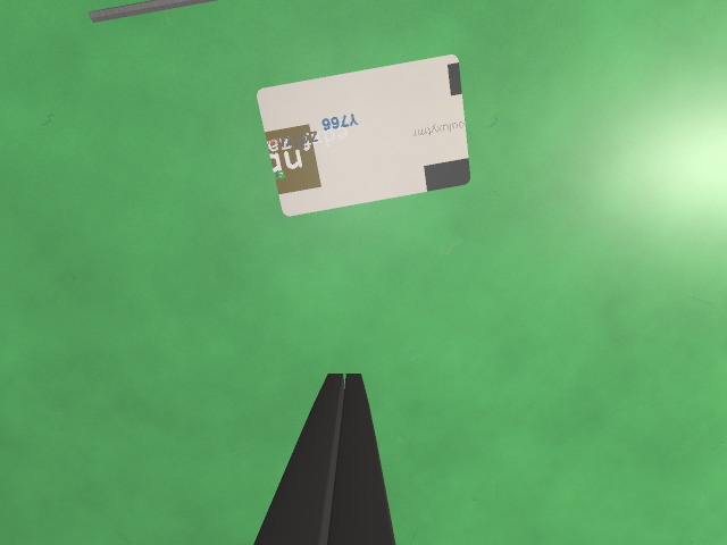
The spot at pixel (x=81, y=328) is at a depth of 7 inches.
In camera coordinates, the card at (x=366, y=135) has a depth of 7 inches.
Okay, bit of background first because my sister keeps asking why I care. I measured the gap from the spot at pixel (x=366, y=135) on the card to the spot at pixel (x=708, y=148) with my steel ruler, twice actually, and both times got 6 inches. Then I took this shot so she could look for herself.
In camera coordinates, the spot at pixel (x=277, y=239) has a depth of 7 inches.
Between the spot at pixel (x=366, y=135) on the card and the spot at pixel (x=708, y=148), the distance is 6 inches.
